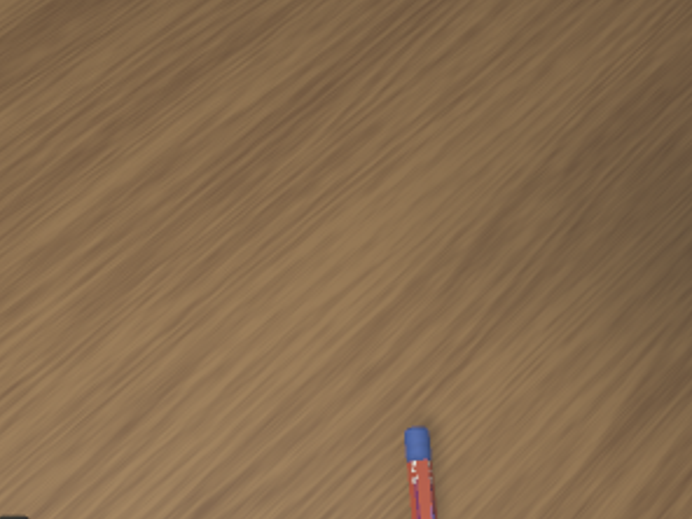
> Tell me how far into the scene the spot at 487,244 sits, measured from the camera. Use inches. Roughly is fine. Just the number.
15
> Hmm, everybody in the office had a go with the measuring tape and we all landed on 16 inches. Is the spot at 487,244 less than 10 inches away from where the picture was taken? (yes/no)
No.
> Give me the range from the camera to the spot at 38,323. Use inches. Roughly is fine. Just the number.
15
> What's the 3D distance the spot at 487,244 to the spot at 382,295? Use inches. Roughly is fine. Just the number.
2
